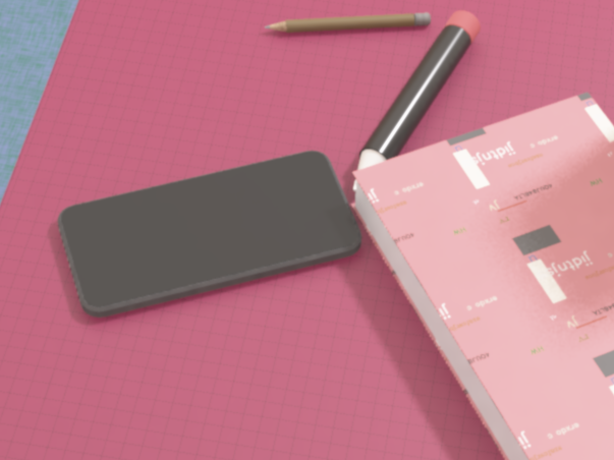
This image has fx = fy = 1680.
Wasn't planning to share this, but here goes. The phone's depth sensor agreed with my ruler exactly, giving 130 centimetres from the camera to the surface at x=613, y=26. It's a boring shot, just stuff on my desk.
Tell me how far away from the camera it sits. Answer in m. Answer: 1.3 metres
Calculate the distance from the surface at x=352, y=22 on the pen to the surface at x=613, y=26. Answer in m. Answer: about 0.203 metres
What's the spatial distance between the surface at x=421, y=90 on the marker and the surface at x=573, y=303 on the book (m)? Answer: about 0.221 metres
